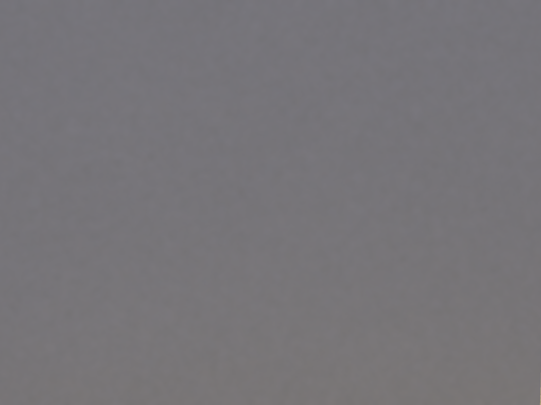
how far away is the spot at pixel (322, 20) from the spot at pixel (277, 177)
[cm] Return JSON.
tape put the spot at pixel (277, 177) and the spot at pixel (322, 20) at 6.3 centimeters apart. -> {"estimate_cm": 6.3}
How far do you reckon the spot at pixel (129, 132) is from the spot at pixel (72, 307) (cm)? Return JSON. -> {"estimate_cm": 7.4}
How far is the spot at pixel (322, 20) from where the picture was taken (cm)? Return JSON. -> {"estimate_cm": 84.4}
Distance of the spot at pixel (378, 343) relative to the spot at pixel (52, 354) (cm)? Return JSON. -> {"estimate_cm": 11.8}
